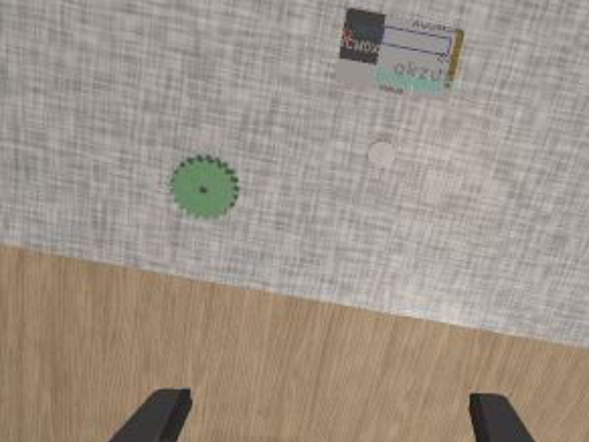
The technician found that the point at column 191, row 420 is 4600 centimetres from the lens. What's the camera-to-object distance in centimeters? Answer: That 4600 centimetres doesn't fit this picture. I'd estimate 147 centimetres.
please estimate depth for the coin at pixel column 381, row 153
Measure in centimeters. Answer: ~40 centimetres
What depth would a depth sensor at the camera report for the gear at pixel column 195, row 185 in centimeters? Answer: ~42 centimetres
